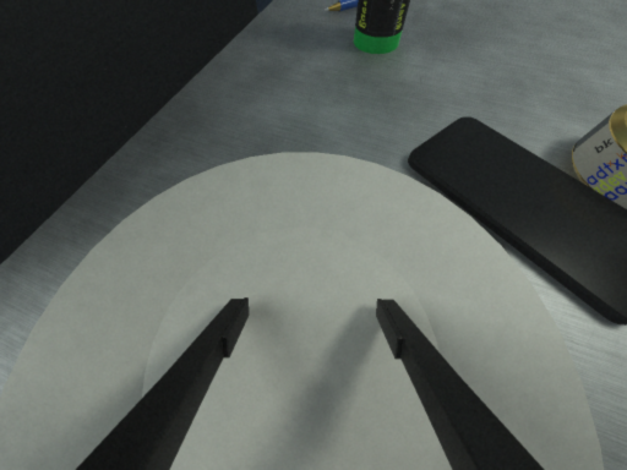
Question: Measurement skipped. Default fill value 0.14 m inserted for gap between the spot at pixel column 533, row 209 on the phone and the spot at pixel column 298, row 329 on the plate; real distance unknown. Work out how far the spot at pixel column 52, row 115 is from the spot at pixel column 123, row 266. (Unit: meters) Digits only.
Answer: 0.24

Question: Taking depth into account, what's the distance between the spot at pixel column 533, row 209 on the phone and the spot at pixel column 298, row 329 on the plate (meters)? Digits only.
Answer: 0.17

